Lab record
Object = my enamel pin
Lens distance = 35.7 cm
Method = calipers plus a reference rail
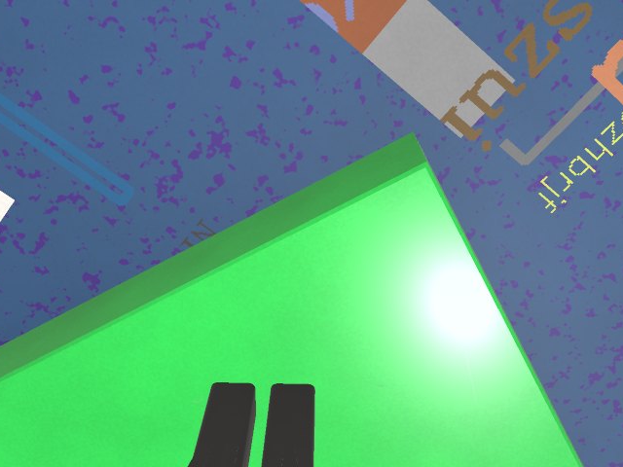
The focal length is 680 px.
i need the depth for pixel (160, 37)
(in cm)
15.9
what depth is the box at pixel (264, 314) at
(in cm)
16.2
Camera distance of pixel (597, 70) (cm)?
16.2
